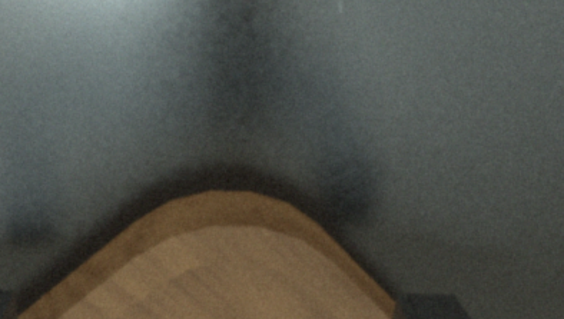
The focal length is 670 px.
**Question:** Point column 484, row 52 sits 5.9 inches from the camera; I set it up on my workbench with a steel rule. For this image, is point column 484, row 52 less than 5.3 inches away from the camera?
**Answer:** No.

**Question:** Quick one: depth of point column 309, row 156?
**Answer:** 6.1 inches.

